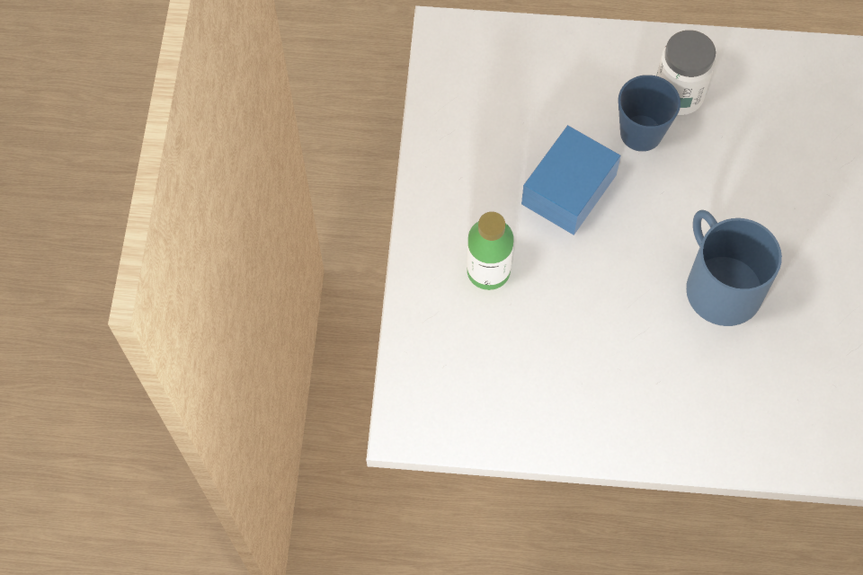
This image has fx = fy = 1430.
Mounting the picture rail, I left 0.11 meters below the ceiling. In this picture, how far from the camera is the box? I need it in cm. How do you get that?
Actual size ~ 8.1 cm
Edges: (542, 159), (598, 199)
Size in the image = sqrt((598 - 542)**2 + (199 - 159)**2) = 69 px
Depth = focal length * actual size / size in the image = 1430 * 8.1 / 69 = 167.9 cm
